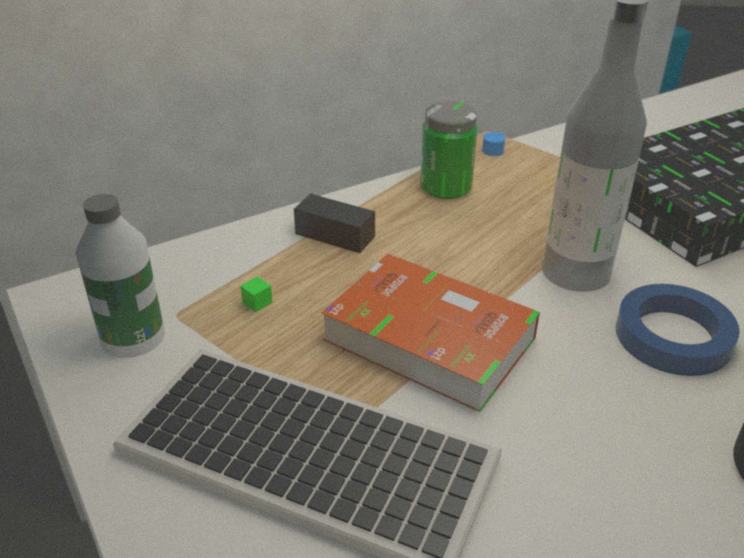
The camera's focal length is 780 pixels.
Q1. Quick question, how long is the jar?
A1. 4.7 inches.

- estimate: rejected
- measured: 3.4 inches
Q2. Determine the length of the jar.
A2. 3.4 inches.

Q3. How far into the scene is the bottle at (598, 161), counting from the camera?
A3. 21.2 inches.

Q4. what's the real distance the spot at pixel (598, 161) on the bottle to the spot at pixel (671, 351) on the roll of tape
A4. 5.4 inches.

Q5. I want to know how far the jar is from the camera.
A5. 26.8 inches.

